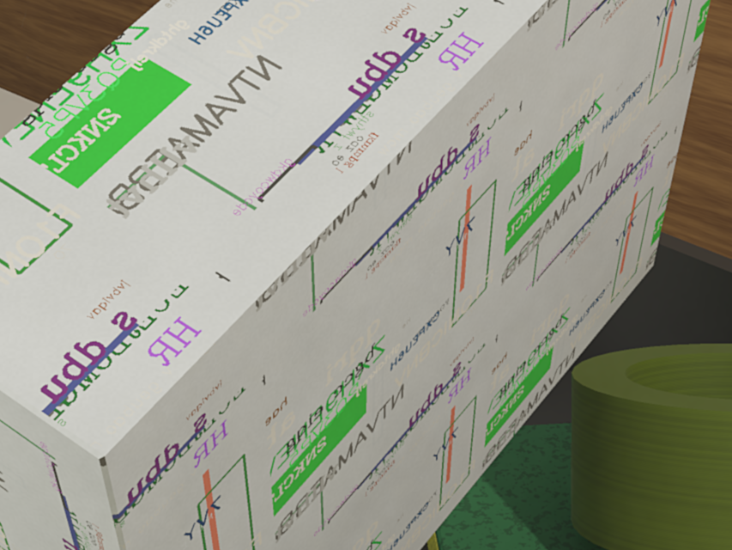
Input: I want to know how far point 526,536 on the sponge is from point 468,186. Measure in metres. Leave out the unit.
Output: 0.235
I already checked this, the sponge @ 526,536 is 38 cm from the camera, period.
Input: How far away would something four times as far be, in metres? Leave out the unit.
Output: 1.52
